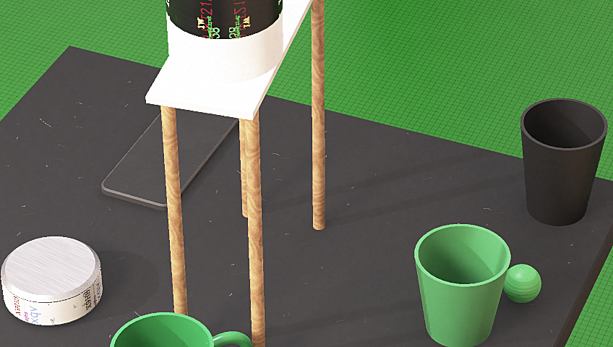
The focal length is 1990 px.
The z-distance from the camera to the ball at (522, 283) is 6 feet.
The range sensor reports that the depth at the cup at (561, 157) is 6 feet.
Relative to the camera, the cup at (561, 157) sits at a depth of 6 feet.
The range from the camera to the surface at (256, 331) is 6 feet.
